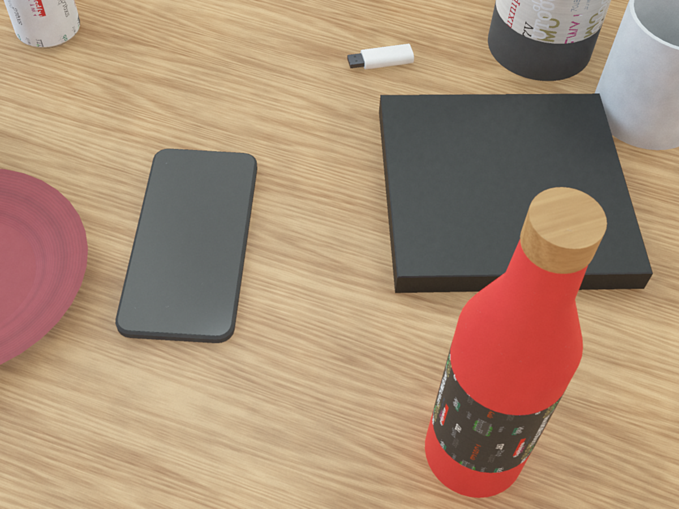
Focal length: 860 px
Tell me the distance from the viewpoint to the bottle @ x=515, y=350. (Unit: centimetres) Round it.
38 cm.
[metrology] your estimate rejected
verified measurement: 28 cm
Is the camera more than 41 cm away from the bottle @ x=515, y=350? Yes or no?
No.
